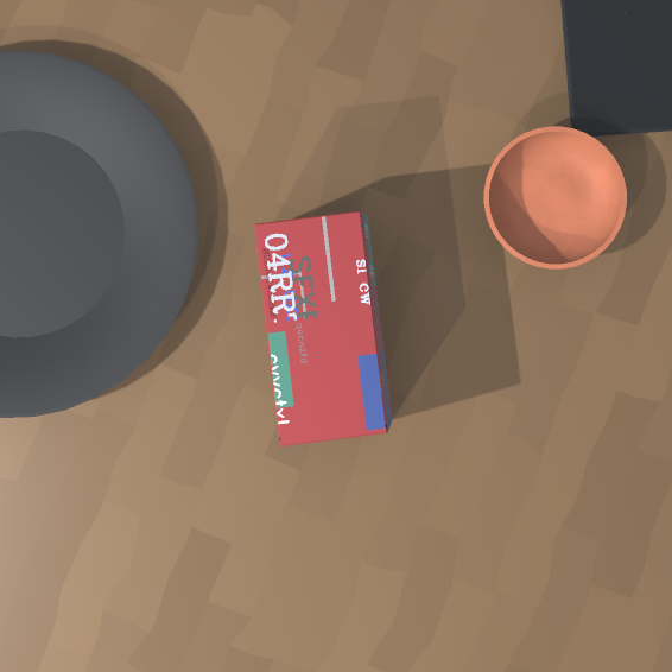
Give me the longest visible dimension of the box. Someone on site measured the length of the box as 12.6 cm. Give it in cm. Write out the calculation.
True size = 12.6 cm, as given
No estimate is needed, so the answer is 12.6 cm.
